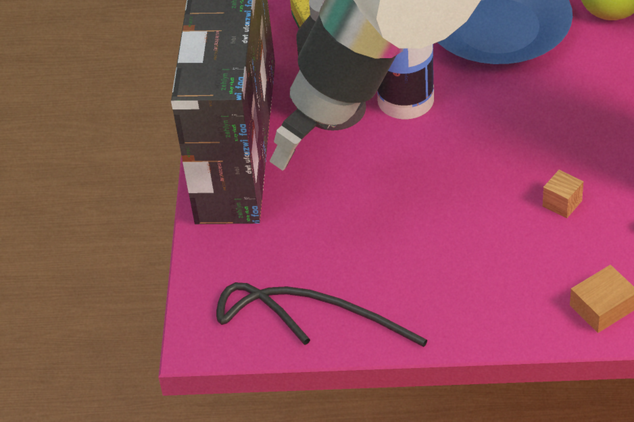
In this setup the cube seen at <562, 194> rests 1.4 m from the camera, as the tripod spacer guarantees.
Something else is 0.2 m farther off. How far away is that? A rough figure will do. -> 1.6 m
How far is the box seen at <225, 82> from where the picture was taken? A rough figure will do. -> 1.3 m
